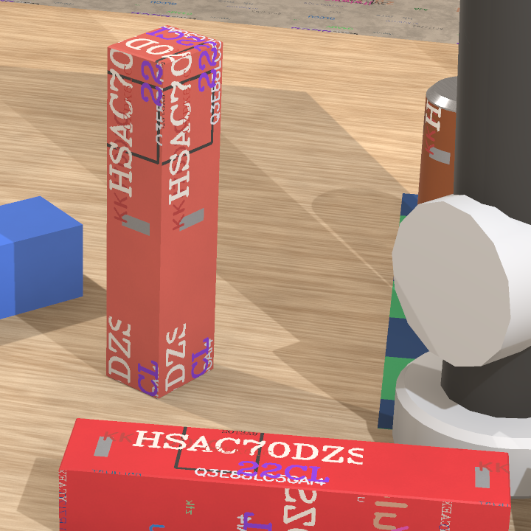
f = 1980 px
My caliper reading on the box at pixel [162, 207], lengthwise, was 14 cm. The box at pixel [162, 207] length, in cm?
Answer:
14 cm
